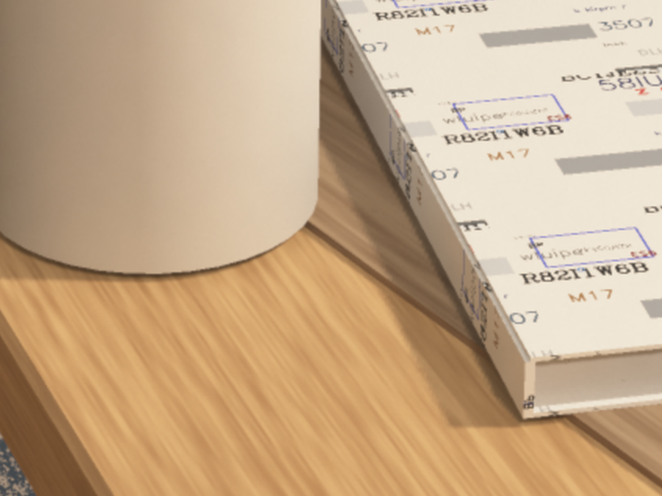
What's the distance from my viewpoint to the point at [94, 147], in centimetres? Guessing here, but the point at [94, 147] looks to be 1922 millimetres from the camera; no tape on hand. 83.6 centimetres
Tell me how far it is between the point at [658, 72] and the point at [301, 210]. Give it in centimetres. 9 centimetres
